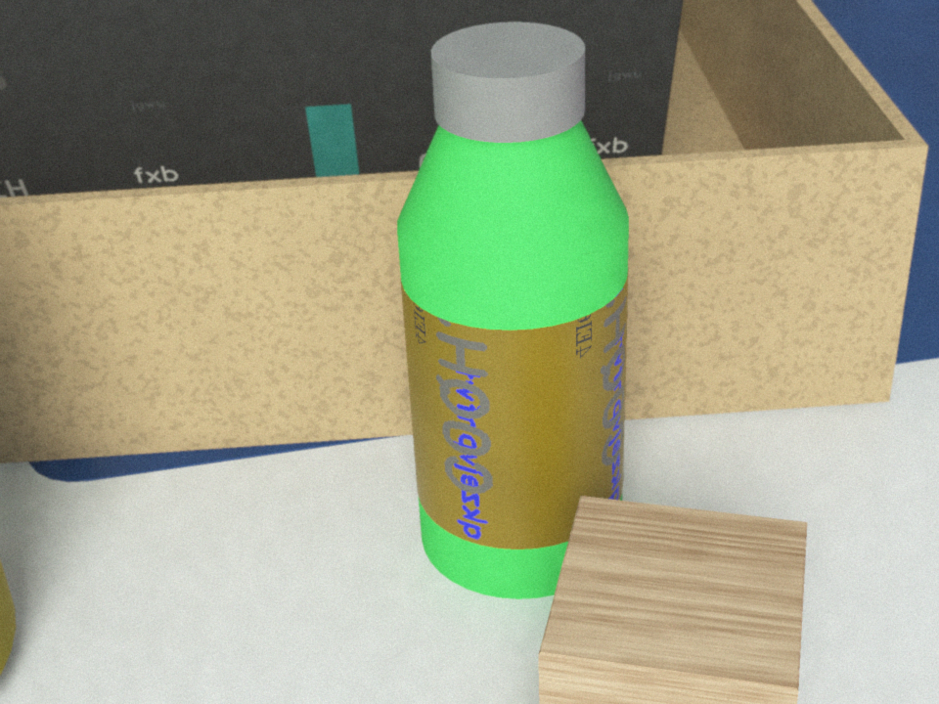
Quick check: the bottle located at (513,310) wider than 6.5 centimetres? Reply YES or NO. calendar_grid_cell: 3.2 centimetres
NO
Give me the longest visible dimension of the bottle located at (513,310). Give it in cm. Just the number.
12.8
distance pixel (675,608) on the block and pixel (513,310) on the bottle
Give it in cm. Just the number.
6.6
